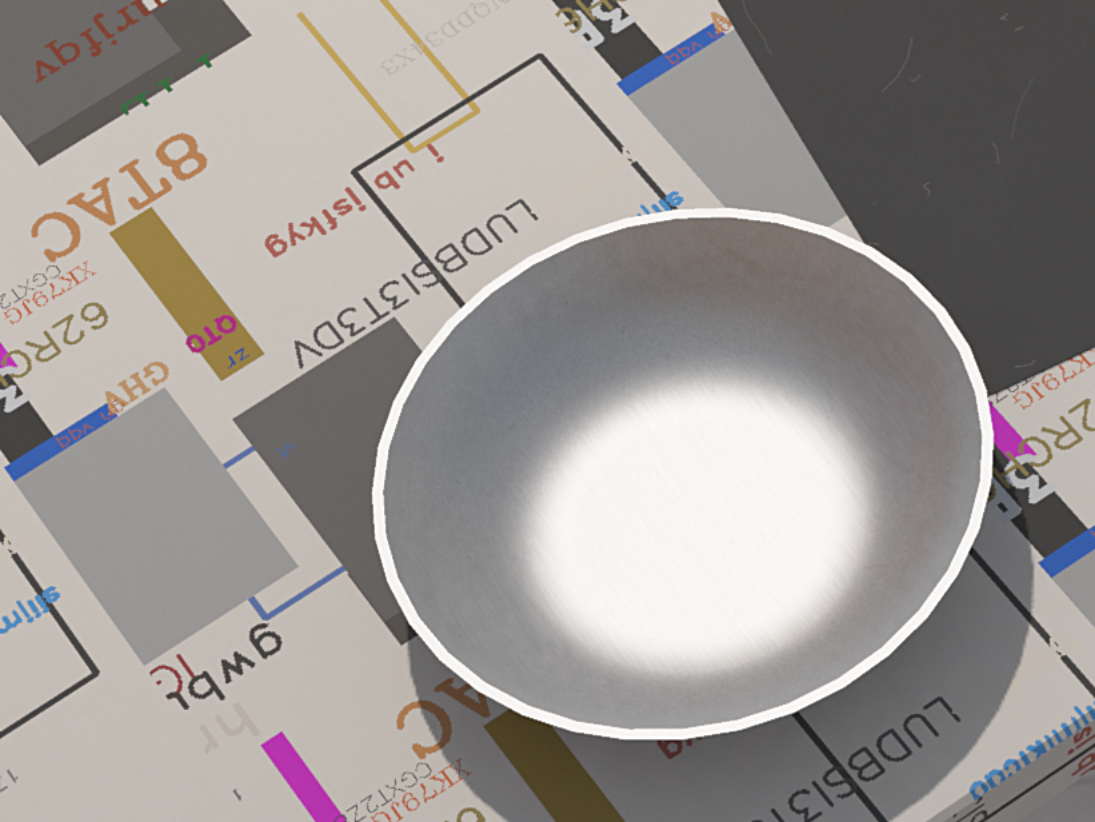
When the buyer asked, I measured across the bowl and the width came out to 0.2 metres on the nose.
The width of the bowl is 0.2 metres.
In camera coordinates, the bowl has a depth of 1.48 metres.
